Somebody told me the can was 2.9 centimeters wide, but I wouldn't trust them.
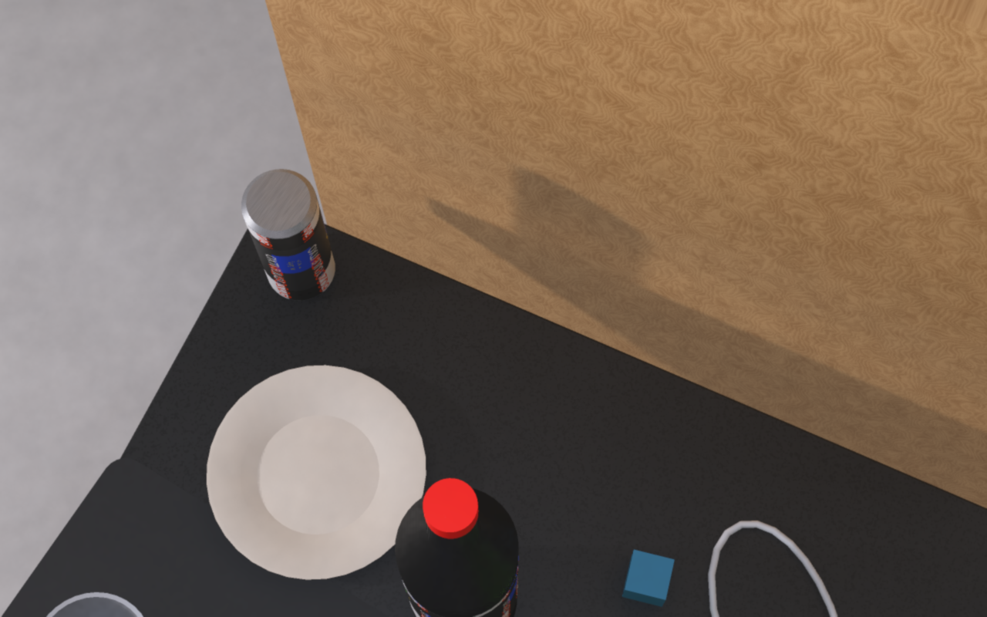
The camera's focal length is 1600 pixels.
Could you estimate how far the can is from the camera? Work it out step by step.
Real size ≈ 5.1 cm
Endpoints: (255, 246), (323, 223)
Size in the image = √((323 − 255)² + (246 − 223)²) = 72 px
Depth = focal length × real size ÷ size in the image = 1600 × 5.1 ÷ 72 = 113.3 cm
